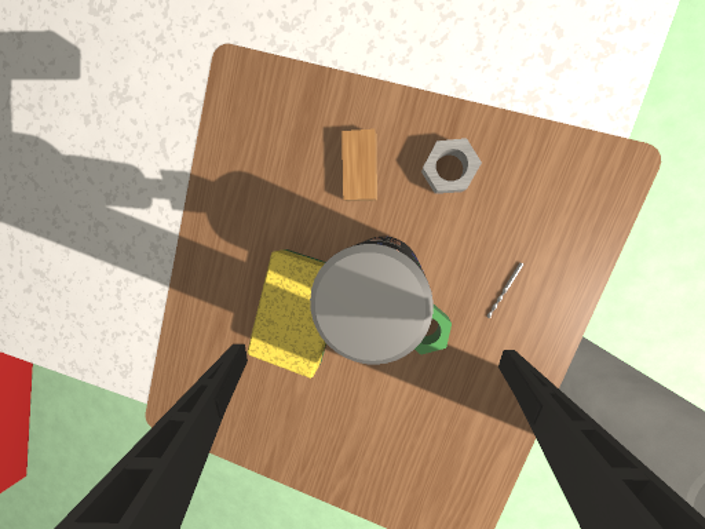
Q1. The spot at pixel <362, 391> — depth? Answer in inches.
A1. ~11.5 inches.

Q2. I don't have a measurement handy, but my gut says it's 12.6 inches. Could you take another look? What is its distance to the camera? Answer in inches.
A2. ~11.5 inches.

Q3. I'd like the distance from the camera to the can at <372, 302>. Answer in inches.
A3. ~6.1 inches.

